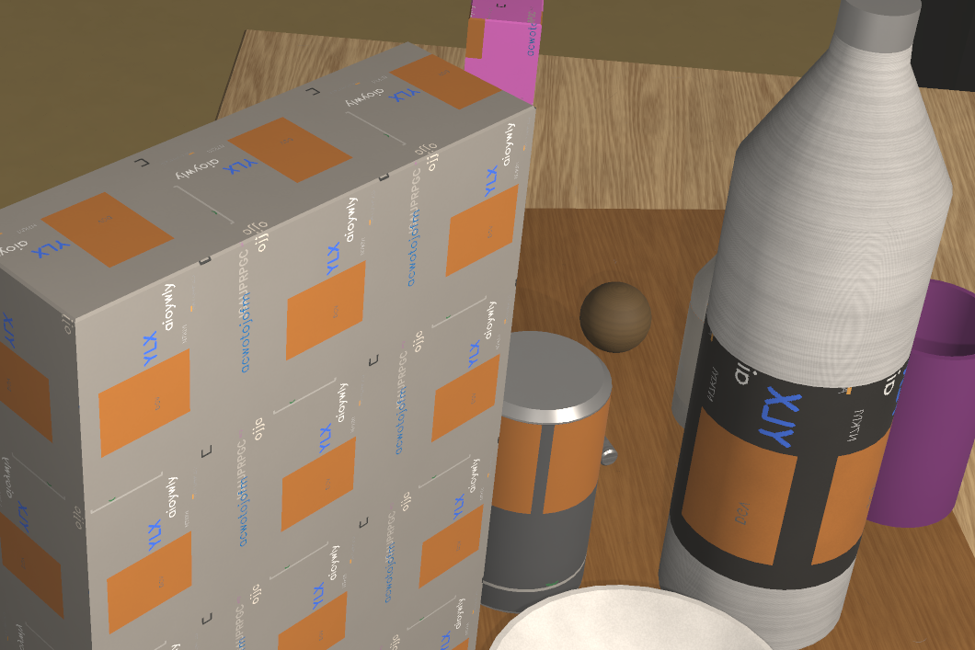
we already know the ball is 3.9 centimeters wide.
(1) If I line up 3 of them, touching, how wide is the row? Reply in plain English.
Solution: That comes to 11.7 centimeters.
